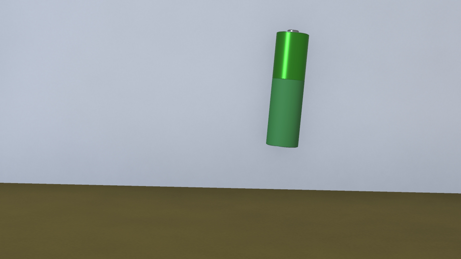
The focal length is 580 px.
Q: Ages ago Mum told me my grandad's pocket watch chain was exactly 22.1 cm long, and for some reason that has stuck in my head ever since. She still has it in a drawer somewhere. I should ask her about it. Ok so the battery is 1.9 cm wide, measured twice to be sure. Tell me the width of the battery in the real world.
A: 1.9 cm
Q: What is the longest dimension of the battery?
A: about 6.9 cm
